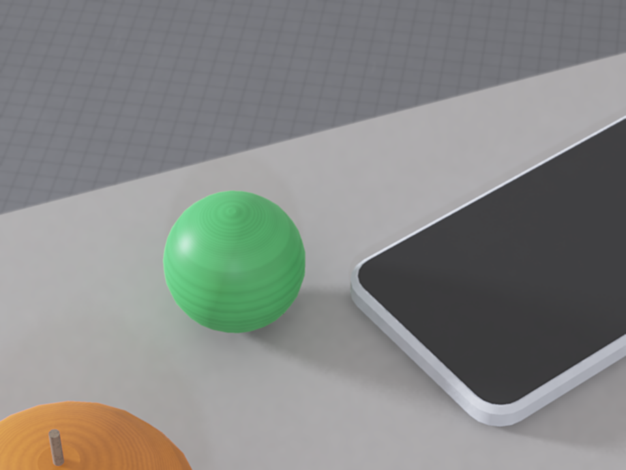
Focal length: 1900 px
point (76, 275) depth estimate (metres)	0.557
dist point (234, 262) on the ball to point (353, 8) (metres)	1.821
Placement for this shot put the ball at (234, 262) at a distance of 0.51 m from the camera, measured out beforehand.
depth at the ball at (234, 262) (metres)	0.51
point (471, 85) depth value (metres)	2.198
